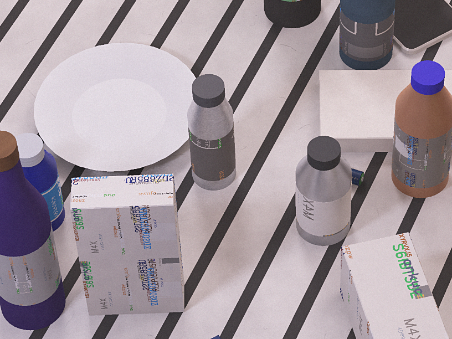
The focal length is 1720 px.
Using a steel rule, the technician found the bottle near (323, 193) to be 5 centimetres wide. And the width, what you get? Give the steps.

Actual span = 5.0 cm (your figure)
There's nothing to calculate: the width is 5.0 cm.
